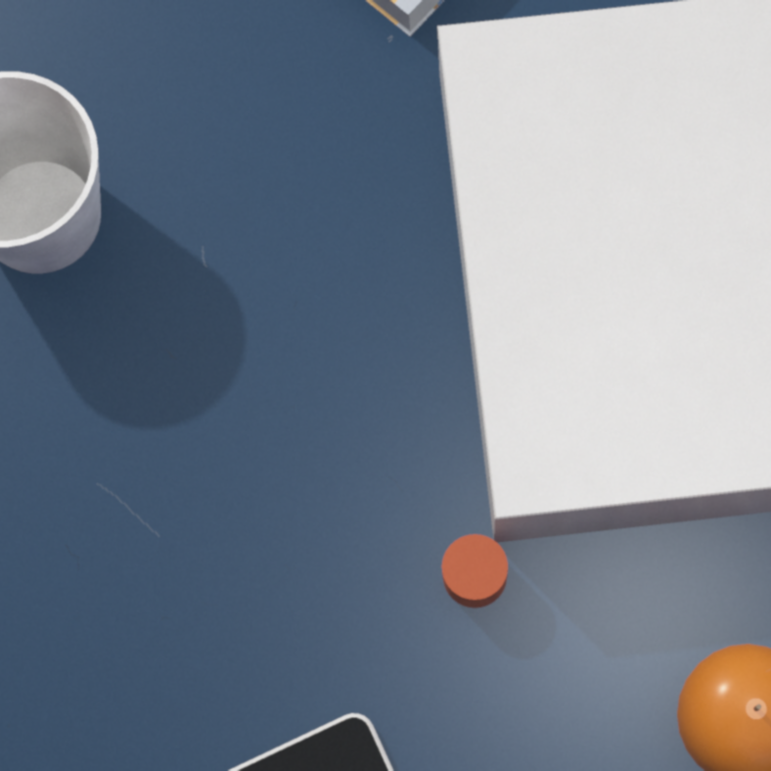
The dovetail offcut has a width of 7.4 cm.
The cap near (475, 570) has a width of 3.2 cm.
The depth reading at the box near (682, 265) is 102.8 cm.
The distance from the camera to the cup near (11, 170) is 110.4 cm.
